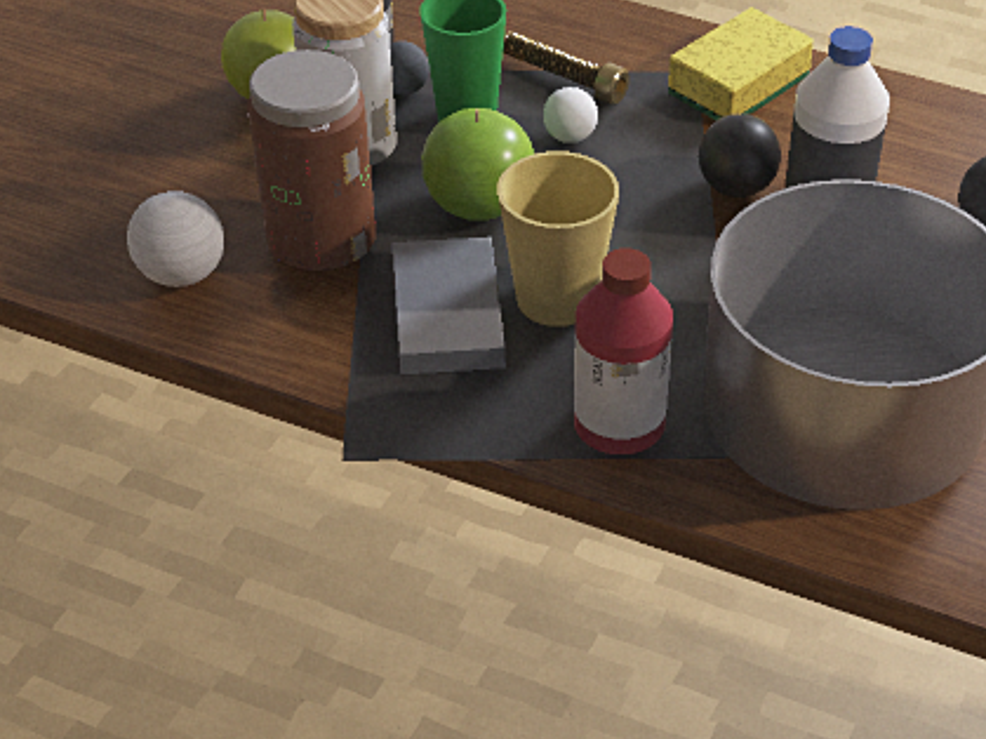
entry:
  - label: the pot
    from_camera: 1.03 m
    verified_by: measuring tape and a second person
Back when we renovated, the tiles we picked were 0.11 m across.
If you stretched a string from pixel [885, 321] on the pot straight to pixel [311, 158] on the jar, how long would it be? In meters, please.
0.33 m
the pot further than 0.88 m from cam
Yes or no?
Yes
